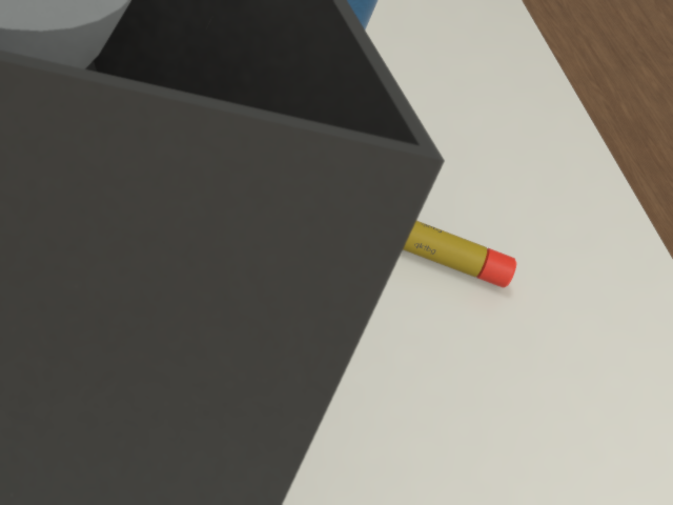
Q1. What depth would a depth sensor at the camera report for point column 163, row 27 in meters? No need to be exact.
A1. 0.58

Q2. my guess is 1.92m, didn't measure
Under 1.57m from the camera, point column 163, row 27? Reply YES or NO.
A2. YES

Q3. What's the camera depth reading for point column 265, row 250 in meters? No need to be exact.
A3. 0.39

